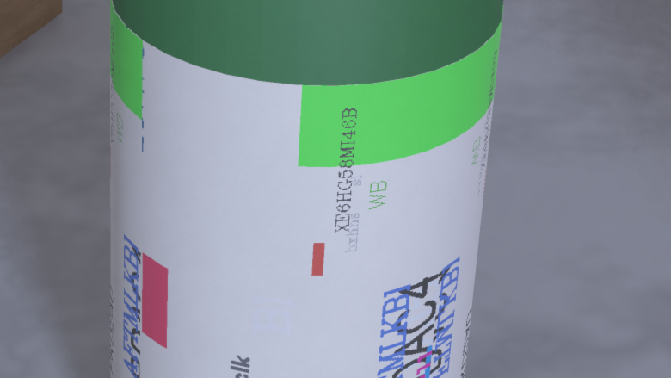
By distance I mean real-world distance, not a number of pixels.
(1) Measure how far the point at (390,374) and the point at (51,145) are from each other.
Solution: 16.8 centimetres
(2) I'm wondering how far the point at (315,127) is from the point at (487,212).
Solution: 16.3 centimetres
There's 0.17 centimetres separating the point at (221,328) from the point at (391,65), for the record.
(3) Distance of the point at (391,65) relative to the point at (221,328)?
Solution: I think there's been a mix-up: it looks like 5.6 centimetres, not 0.17 centimetres.
